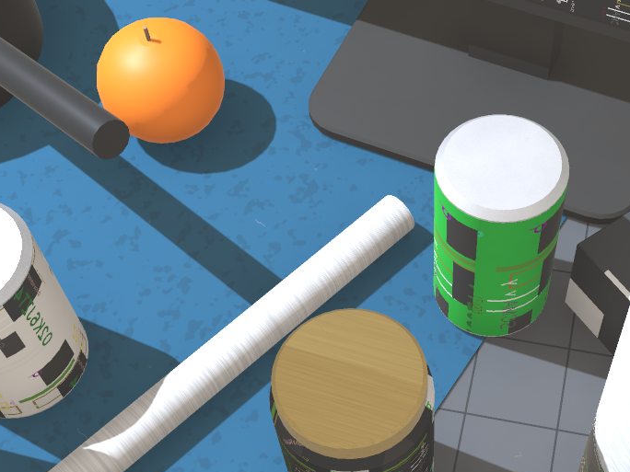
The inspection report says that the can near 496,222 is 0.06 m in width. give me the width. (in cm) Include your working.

Real span = 6.0 cm (your figure)
There's nothing to calculate: the width is 6.0 cm.
